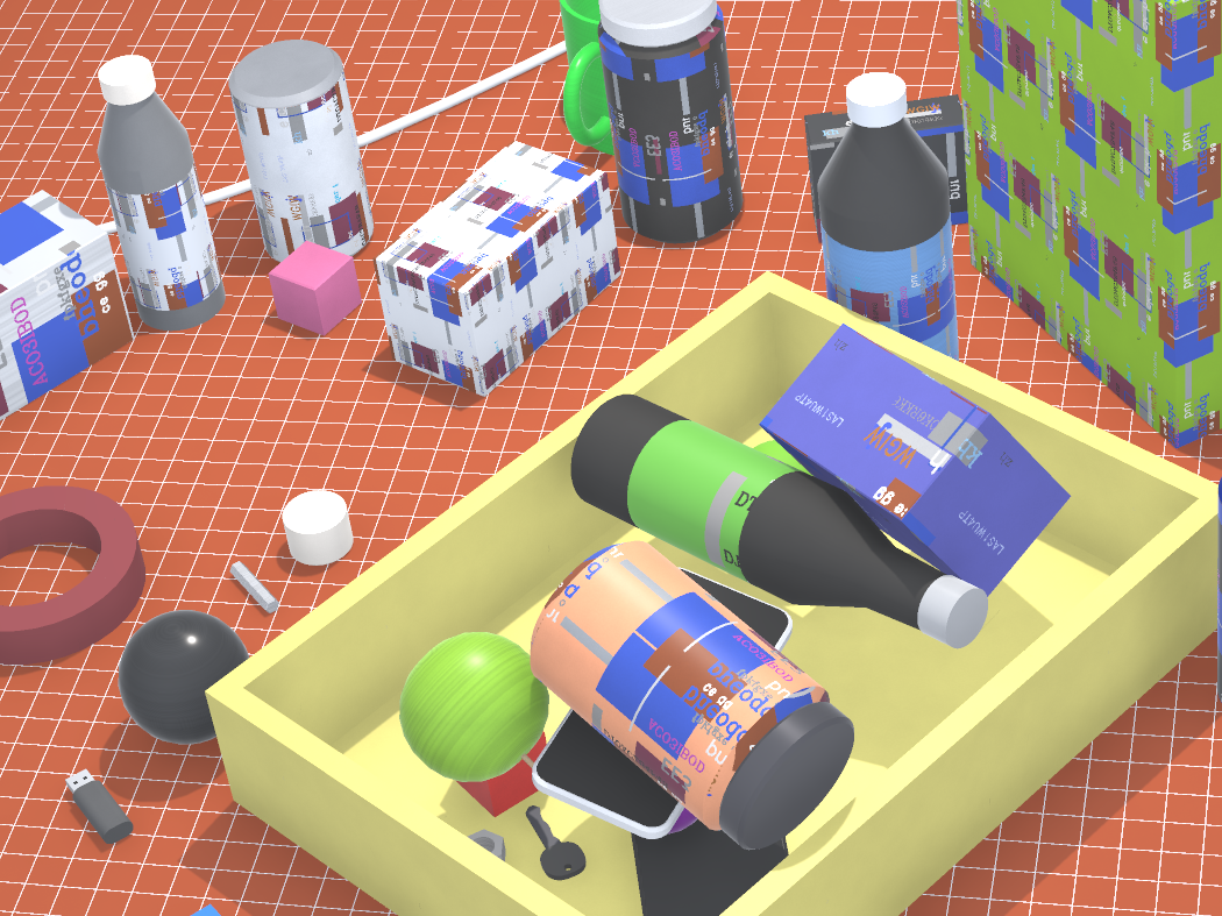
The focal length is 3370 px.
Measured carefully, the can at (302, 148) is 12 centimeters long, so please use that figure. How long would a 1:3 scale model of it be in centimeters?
It works out to 4 centimeters.
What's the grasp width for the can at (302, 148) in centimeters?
6 centimeters wide.
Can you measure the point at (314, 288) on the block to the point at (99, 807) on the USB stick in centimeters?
I get 39 centimeters.
